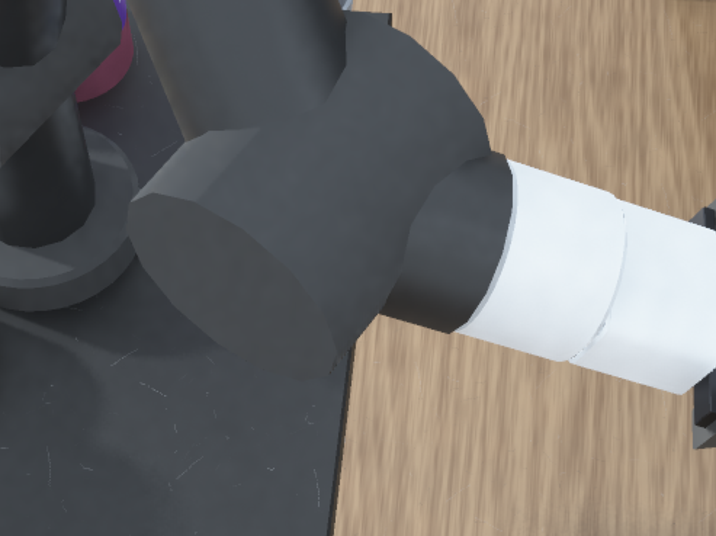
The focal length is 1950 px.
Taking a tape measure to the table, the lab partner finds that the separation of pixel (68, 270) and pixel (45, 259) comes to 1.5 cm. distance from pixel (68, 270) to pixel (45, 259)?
1.5 cm
